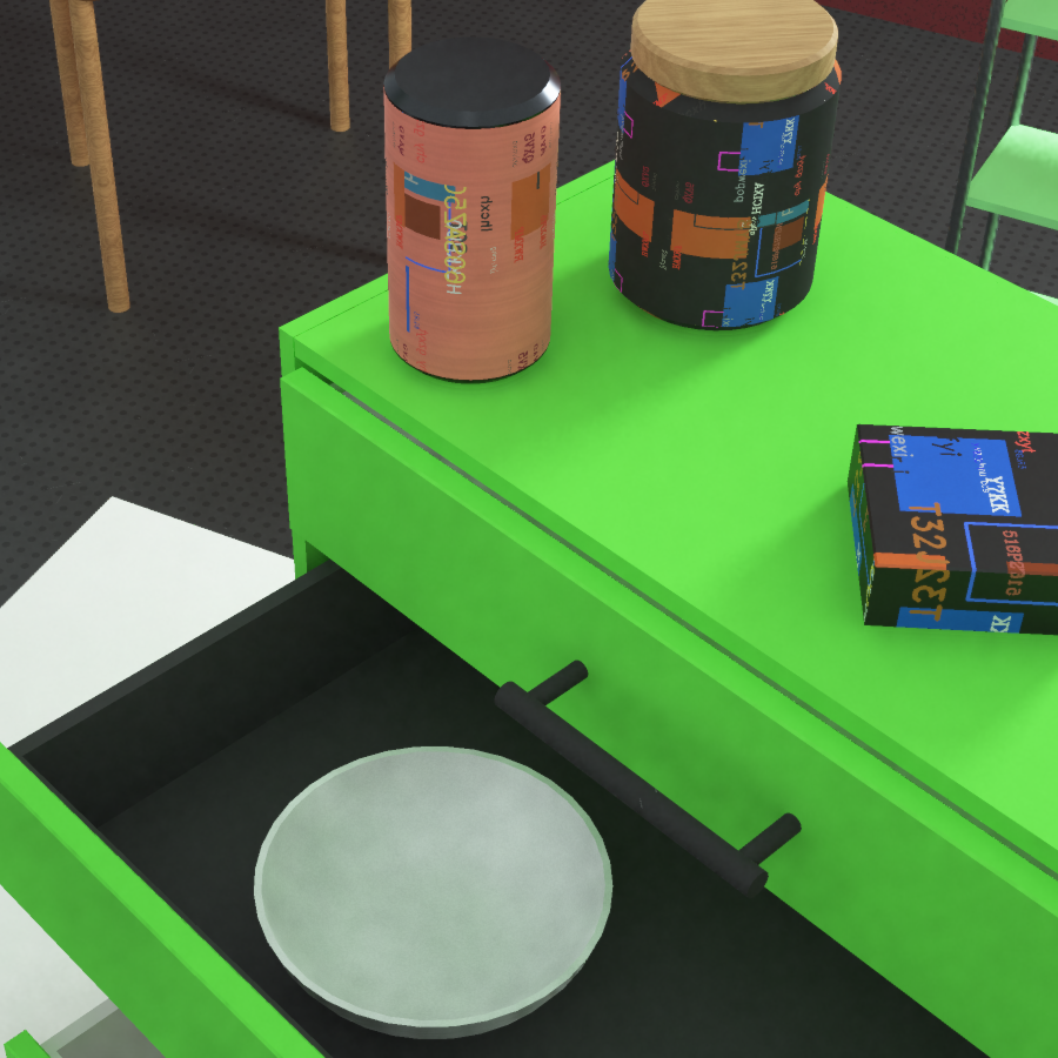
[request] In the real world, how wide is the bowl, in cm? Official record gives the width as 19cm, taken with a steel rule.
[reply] 19cm wide.
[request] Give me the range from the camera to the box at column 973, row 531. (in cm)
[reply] 93cm from the camera.
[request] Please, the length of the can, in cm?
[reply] 18cm end to end.
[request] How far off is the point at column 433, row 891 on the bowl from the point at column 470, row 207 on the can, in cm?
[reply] Straight line: 39cm.
